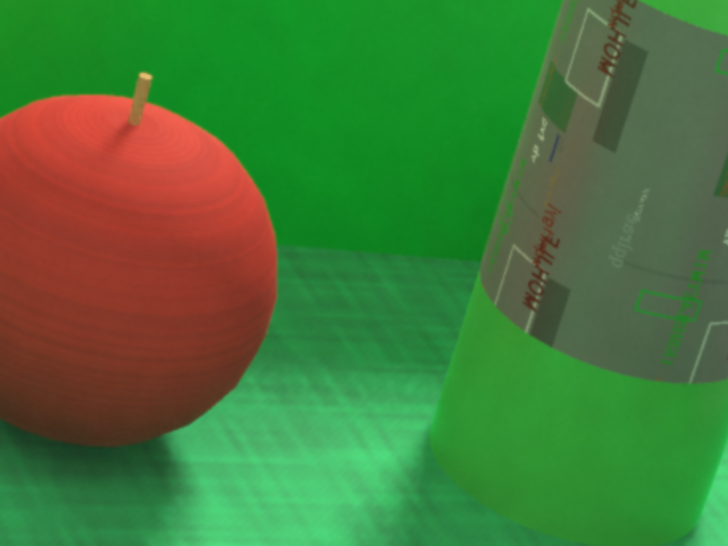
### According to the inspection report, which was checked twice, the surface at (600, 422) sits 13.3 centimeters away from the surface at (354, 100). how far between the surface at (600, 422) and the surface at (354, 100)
13.3 centimeters

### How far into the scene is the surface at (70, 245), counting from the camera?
about 74.1 centimeters

